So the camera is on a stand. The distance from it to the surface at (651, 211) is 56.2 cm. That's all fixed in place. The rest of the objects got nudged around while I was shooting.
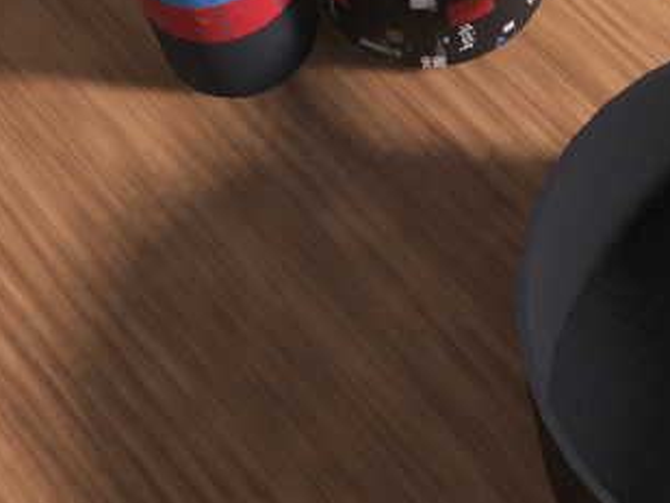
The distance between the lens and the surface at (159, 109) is 61.7 cm.
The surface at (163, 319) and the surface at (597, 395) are 14.5 cm apart.
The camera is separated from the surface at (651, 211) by 56.2 cm.
